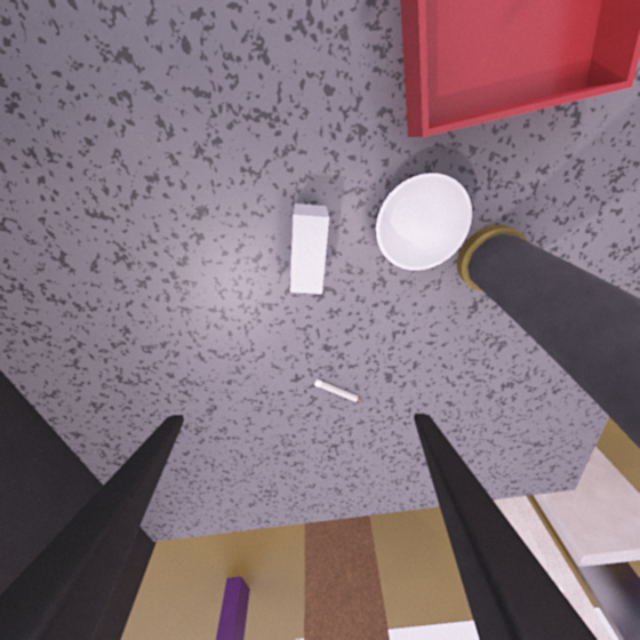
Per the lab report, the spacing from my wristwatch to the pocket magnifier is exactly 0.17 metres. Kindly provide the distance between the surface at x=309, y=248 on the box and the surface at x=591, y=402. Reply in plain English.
Roughly 0.628 metres in a straight line.
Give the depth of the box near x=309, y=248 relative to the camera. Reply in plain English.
That's 0.352 metres.
